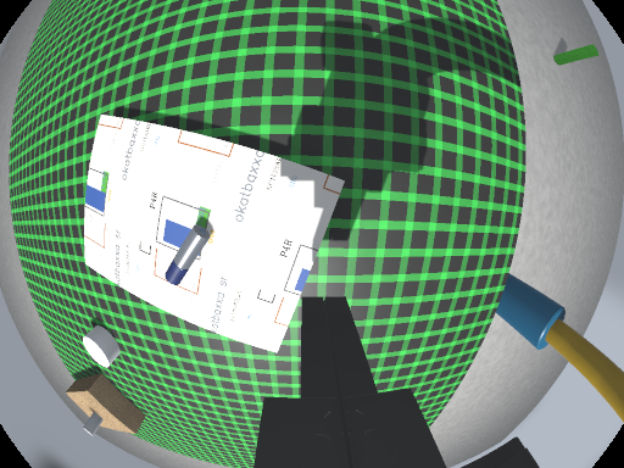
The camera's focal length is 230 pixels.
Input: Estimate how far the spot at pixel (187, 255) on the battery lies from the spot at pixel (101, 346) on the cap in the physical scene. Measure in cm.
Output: 23
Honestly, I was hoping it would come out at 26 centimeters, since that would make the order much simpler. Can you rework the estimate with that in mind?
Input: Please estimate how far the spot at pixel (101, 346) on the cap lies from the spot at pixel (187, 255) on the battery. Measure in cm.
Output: 23
